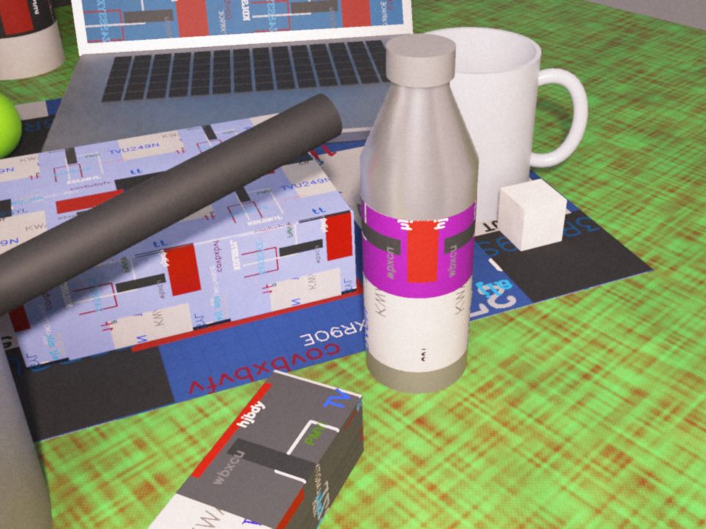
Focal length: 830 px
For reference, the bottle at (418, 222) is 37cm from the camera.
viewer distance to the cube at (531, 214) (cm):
52
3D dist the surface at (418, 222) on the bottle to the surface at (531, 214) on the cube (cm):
18
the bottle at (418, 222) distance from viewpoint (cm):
37
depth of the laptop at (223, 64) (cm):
80
